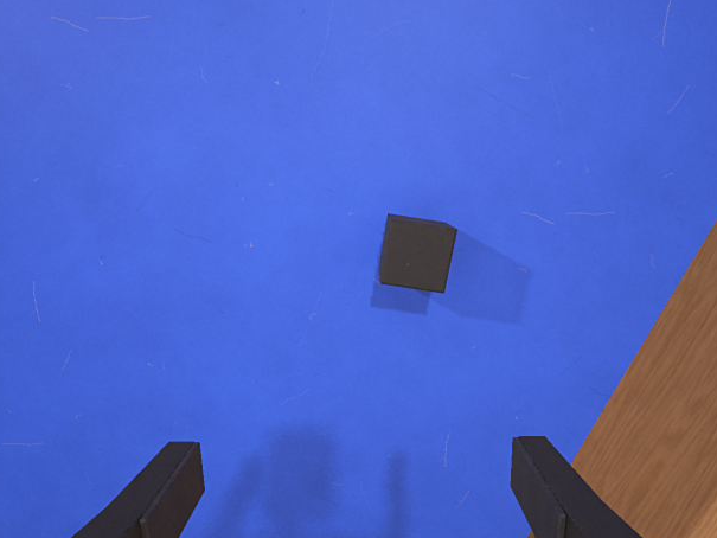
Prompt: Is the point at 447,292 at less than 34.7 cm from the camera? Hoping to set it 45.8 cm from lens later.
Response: yes

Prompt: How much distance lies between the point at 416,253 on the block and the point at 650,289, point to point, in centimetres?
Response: about 15.7 cm

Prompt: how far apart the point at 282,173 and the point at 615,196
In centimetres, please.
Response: about 19.8 cm

